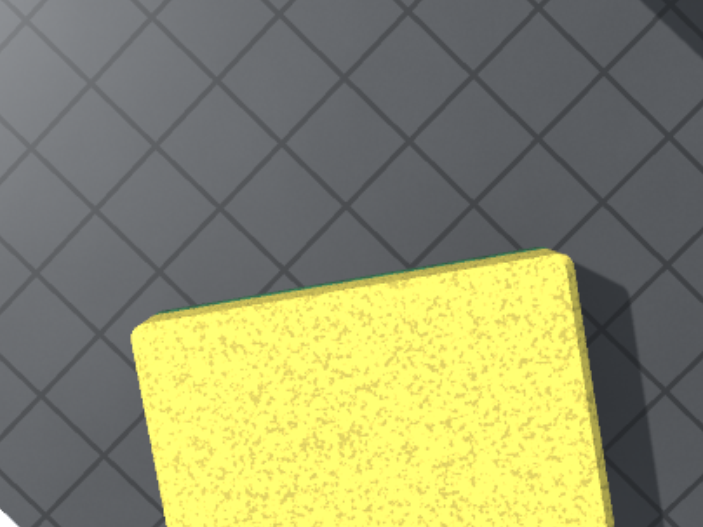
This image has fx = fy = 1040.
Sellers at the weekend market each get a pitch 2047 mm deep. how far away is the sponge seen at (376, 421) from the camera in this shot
The sponge seen at (376, 421) sits about 213 mm away.
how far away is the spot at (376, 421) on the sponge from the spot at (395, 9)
approx 91 mm
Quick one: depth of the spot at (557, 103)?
It's 233 mm away.
